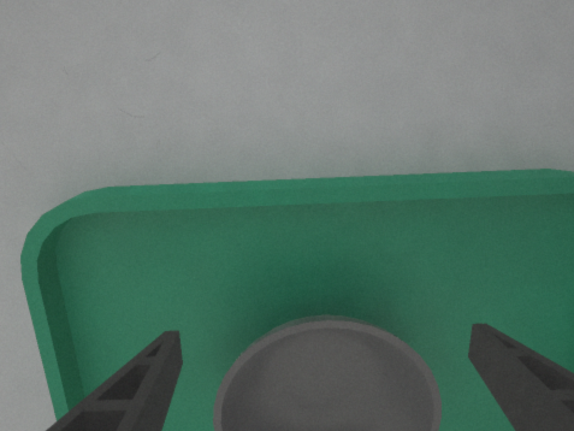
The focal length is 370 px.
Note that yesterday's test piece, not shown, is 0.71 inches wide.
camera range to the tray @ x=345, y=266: 6.2 inches.
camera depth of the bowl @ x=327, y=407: 6.8 inches.
